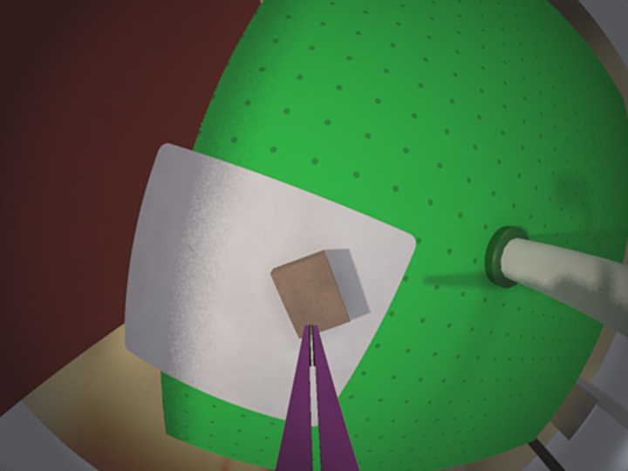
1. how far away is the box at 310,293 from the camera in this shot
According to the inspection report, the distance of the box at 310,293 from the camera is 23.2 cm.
23.2 cm
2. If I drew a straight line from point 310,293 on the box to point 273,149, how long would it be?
14.9 cm
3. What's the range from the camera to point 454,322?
26.7 cm
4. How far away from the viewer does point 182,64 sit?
46.9 cm
